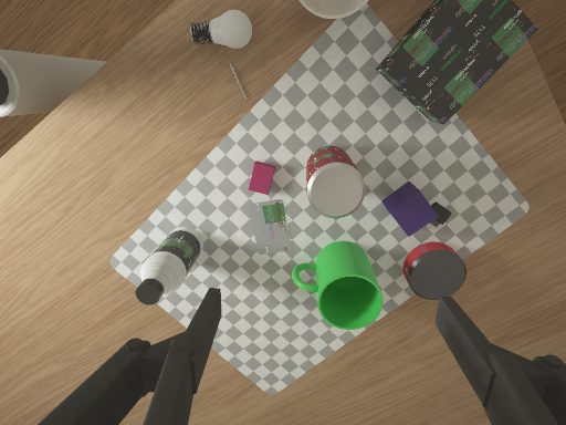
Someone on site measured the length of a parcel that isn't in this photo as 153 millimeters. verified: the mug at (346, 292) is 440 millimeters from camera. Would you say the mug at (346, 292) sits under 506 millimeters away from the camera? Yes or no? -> yes
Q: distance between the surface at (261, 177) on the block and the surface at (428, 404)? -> It comes to 409 millimeters.
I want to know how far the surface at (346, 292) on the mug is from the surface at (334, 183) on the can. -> 184 millimeters
